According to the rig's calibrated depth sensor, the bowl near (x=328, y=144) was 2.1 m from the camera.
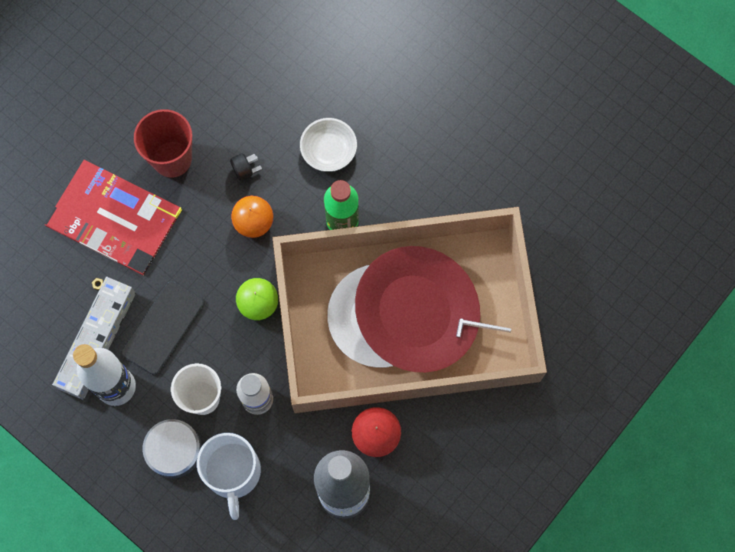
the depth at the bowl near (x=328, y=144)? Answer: 2.1 m
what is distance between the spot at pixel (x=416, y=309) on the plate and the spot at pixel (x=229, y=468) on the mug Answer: 0.38 m
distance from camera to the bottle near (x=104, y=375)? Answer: 1.84 m
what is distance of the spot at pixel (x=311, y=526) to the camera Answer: 1.94 m
